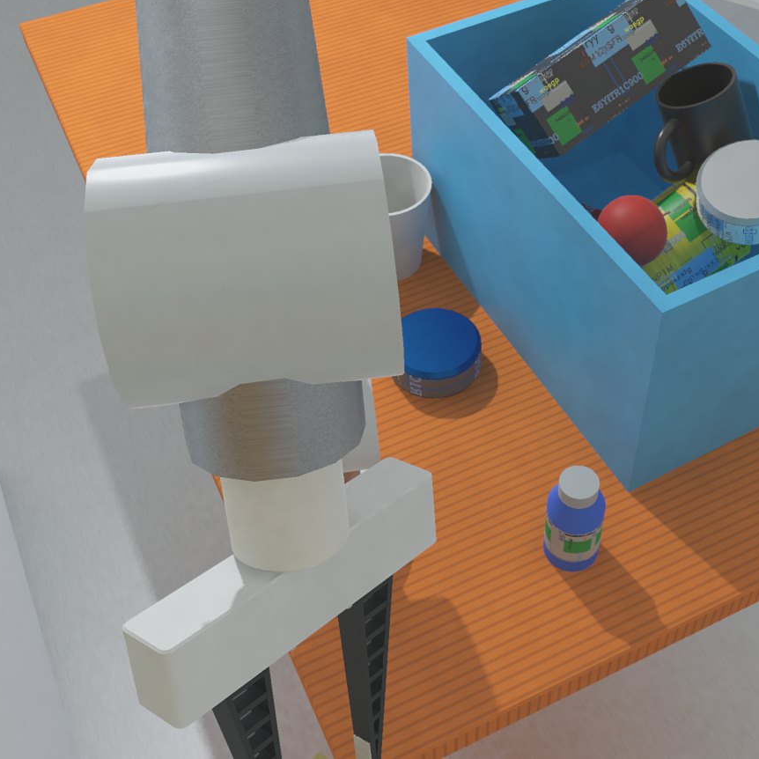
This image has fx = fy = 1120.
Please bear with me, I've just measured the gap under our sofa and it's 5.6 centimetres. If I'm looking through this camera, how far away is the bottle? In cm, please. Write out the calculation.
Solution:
Physical span ≈ 4.2 cm
Opposite edges: (546, 515), (602, 521)
Apparent span = √((602 - 546)² + (521 - 515)²) = 56 px
Distance from the camera = focal length × physical span / apparent span = 1120 × 4.2 / 56 = 84.0 cm
